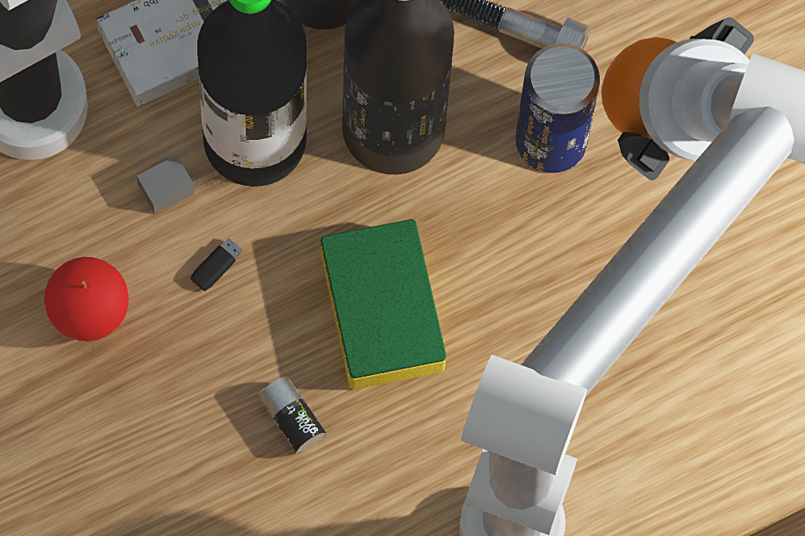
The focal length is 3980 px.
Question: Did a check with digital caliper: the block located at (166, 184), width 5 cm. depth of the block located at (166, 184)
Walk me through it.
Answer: Actual size = 5.0 cm, as given
Edge pixels: (143, 196), (187, 173)
Apparent size = √((187 - 143)² + (196 - 173)²) = 50 px
Distance = focal length · actual size / apparent size = 3980 · 5.0 / 50 = 398.0 cm
